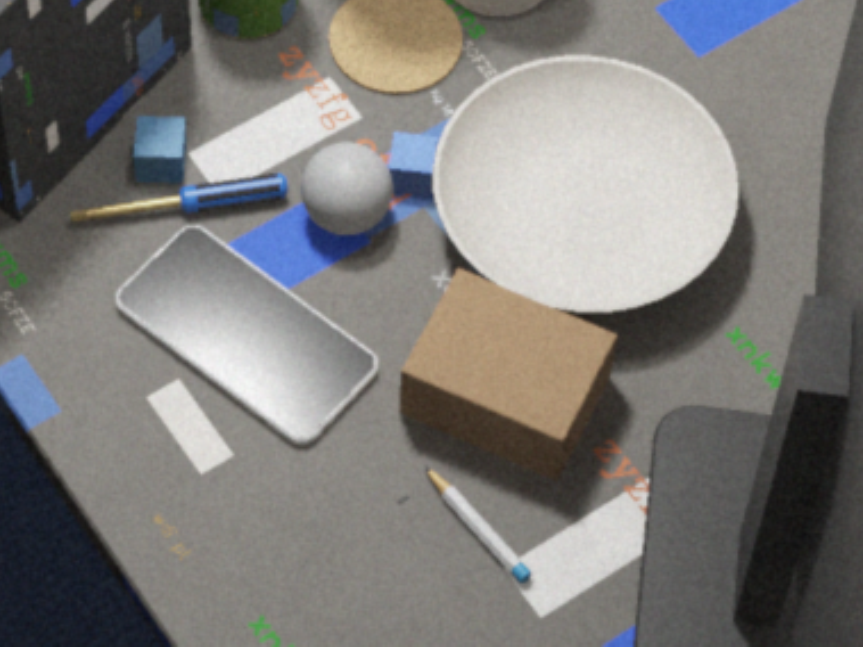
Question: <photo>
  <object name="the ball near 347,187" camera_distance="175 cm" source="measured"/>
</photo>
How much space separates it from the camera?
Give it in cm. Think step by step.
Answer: Depth ≈ 175.0 cm (given)
No estimate is needed, so the answer is 175.0 cm.
